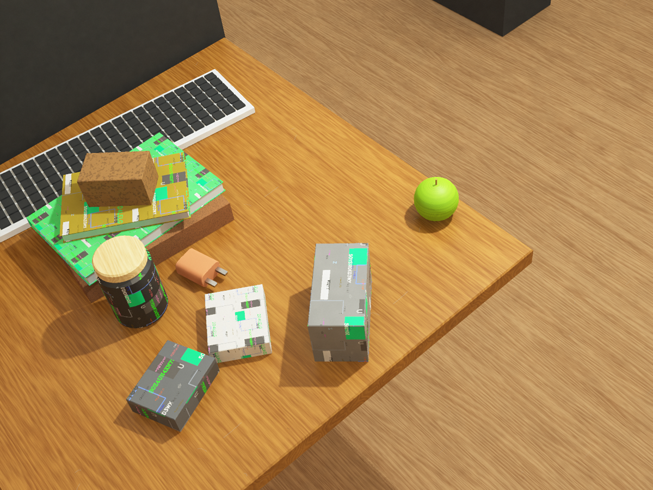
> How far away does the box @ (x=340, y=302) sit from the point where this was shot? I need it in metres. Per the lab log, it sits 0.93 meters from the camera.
0.93 meters.
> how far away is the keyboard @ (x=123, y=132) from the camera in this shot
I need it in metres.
Around 1.247 meters.
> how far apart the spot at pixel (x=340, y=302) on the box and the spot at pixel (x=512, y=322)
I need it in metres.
Around 0.825 meters.
